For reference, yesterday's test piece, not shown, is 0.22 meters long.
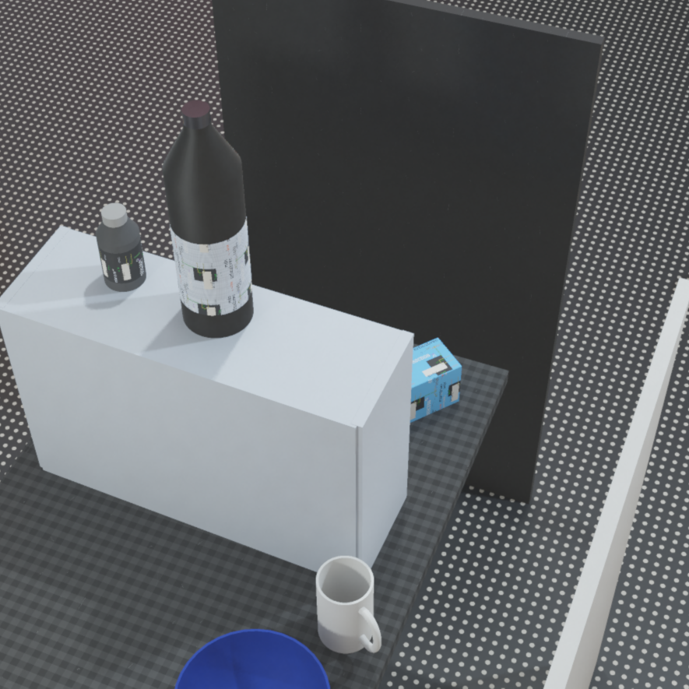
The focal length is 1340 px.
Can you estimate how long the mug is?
0.13 meters.
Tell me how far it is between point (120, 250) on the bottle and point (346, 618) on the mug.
0.53 meters.
